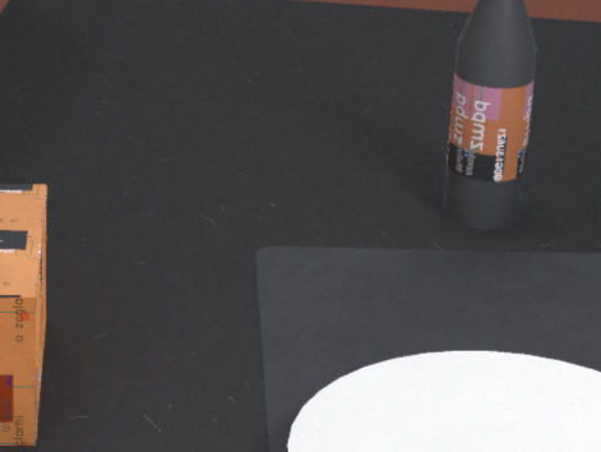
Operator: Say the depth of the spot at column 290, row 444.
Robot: 1.145 meters
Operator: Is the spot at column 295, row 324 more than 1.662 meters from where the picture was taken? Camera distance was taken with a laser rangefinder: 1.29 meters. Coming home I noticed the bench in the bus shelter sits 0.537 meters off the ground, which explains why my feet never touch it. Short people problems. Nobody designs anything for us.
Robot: No
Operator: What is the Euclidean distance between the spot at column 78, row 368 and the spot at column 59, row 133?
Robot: 0.384 meters
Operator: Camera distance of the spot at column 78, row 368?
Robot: 1.224 meters
